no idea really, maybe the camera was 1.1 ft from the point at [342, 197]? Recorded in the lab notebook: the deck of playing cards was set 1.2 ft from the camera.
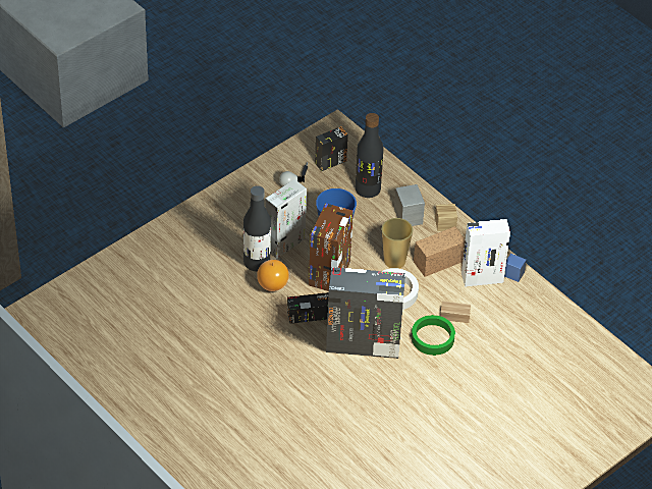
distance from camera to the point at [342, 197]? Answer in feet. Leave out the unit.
16

